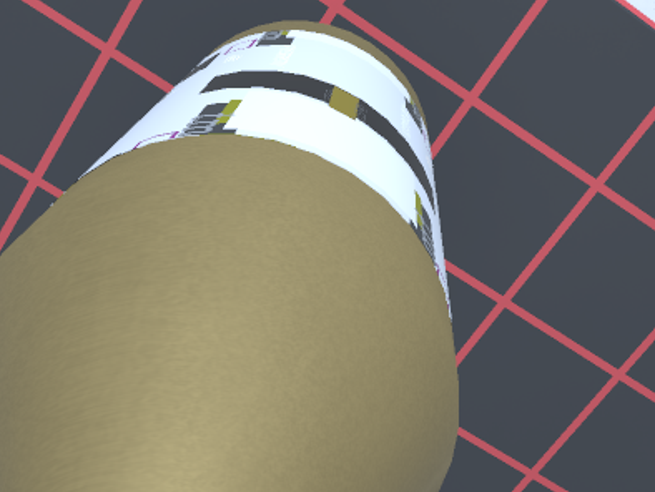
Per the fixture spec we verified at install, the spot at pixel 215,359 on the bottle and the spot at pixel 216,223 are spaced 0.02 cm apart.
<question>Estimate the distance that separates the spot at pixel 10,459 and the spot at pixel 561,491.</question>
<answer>Roughly 0.2 meters.</answer>
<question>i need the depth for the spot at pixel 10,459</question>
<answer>Roughly 0.09 meters.</answer>
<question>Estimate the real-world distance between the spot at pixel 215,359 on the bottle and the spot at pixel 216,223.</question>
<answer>Roughly 0.02 meters. The 0.02 cm figure must have the wrong number or unit.</answer>
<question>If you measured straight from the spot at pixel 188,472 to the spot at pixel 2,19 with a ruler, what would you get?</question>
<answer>Roughly 0.17 meters.</answer>
